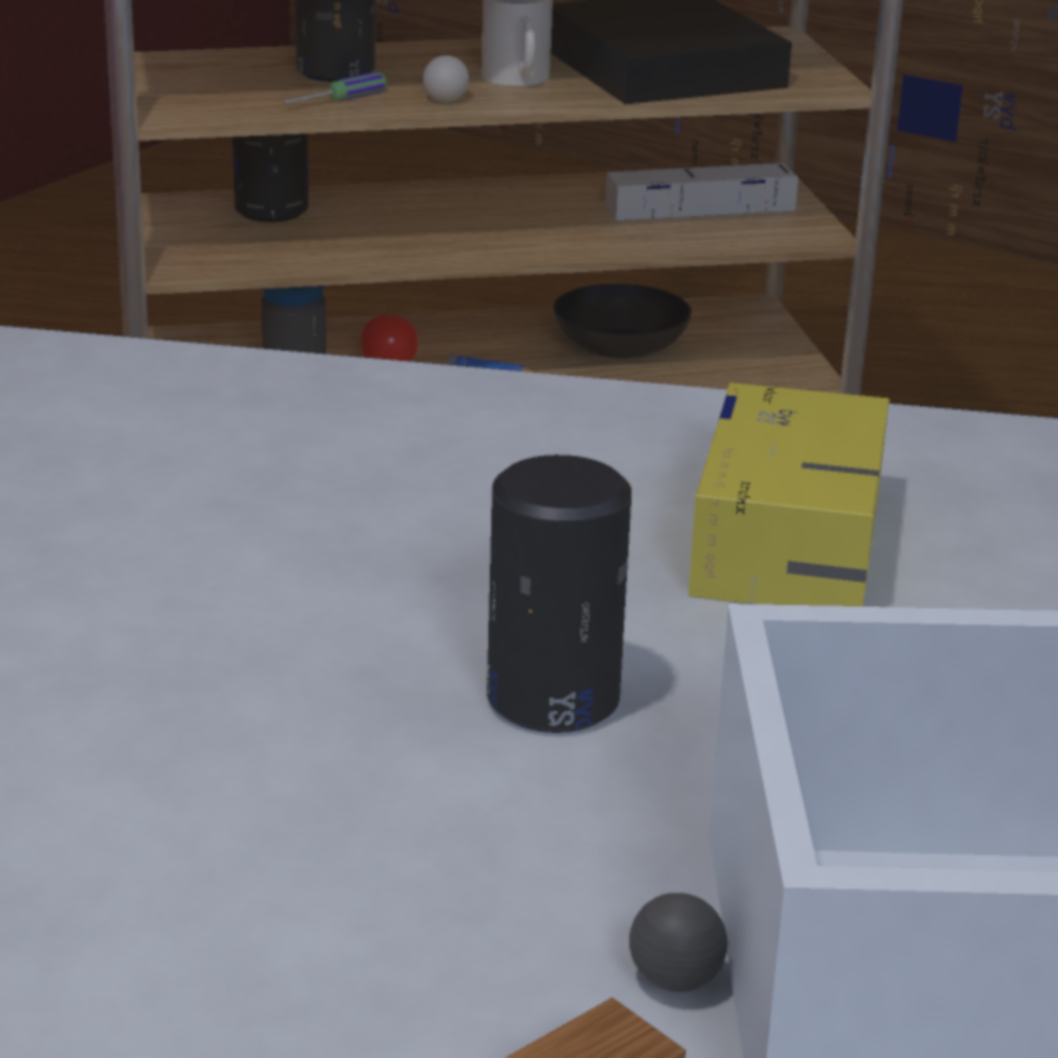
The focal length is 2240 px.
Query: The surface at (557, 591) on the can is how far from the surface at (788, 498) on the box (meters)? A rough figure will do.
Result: 0.19
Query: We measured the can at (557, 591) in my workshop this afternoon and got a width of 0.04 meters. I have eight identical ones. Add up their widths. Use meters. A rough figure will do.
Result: 0.32
